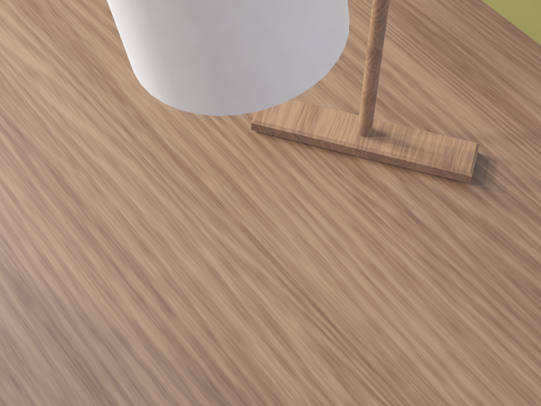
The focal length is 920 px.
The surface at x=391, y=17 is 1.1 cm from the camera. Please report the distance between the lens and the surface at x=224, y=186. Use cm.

Around 64 cm.

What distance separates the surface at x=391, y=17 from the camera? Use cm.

Roughly 73.3 cm. The 1.1 cm figure must have the wrong number or unit.

